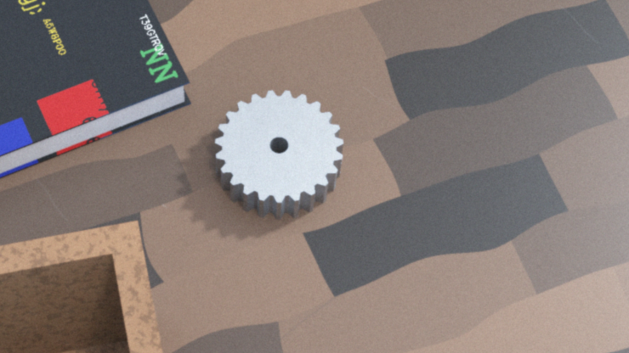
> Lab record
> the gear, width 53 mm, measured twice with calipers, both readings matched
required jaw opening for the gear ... 53 mm
